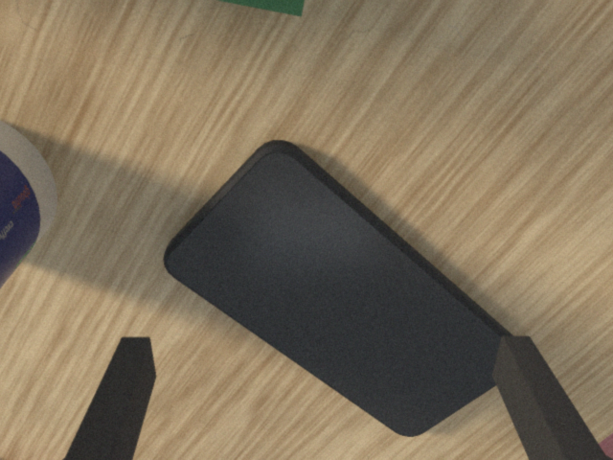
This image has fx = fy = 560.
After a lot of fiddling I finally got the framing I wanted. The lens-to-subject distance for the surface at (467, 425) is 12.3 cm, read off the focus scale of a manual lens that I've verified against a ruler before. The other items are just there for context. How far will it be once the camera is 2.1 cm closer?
That would be 10.2 cm.
